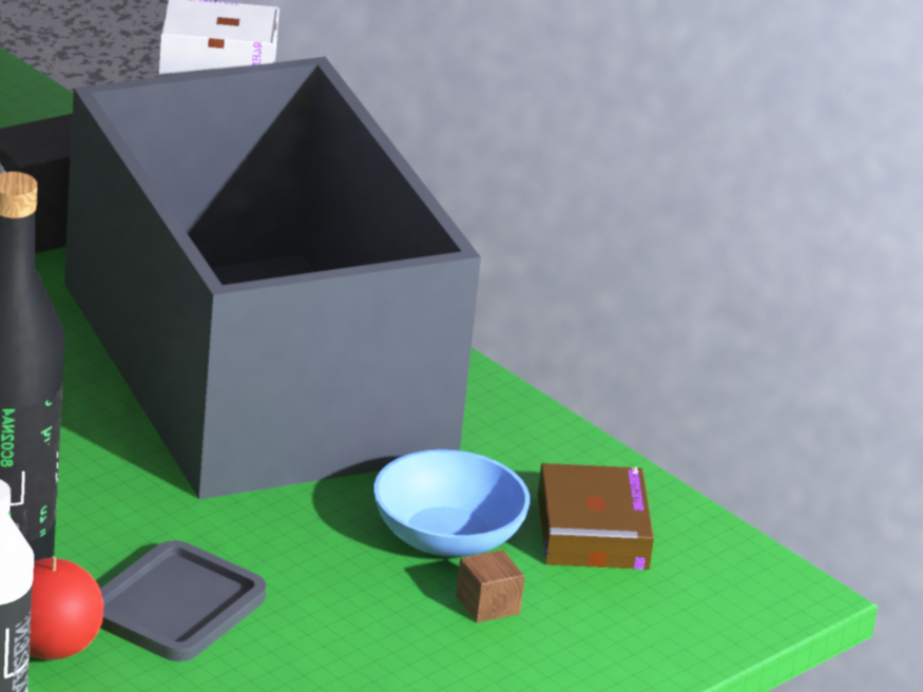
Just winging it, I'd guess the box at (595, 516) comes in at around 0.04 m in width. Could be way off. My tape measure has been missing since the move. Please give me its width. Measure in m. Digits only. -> 0.08
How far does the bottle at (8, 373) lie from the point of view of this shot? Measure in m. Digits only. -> 2.92
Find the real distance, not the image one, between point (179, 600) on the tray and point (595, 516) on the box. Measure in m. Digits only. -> 0.3
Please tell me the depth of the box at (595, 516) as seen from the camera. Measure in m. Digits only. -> 3.09
